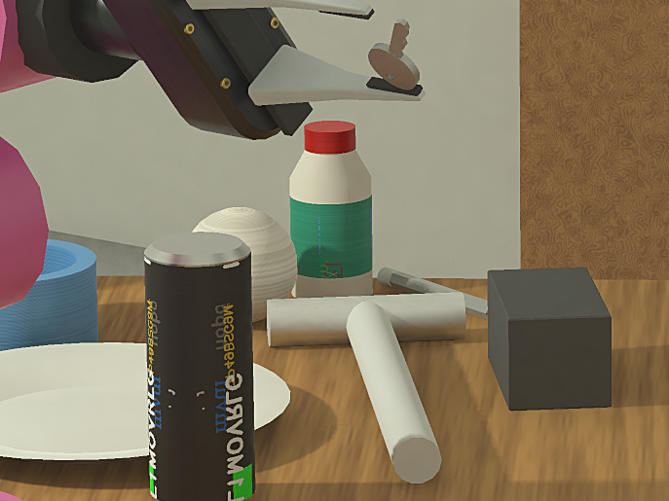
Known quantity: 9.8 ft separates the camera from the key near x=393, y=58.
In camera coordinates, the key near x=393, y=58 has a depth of 9.8 ft.
